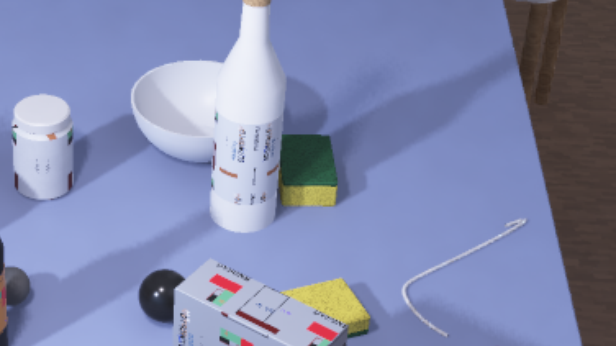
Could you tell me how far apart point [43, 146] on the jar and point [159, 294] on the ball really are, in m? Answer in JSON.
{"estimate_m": 0.26}
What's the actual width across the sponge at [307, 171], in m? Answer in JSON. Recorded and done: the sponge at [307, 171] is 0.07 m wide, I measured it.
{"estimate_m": 0.07}
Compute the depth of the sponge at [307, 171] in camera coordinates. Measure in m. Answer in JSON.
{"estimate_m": 1.97}
